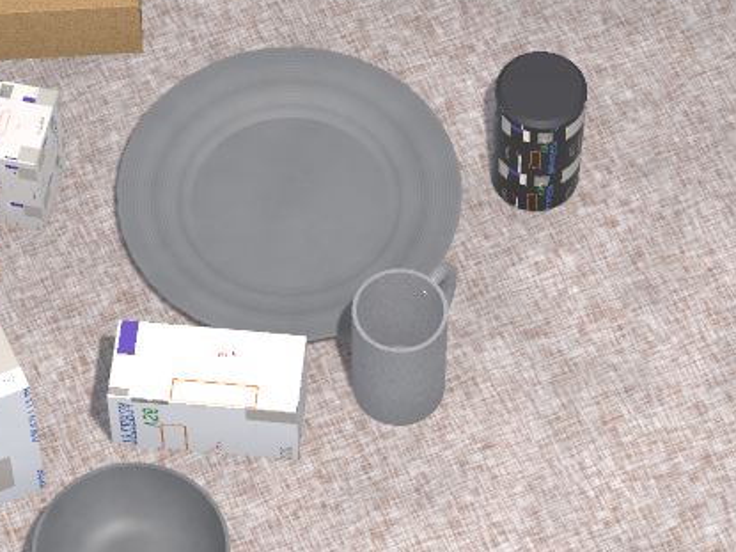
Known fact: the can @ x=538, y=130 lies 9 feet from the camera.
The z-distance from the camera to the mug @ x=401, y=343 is 9 feet.
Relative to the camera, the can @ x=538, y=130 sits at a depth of 9 feet.
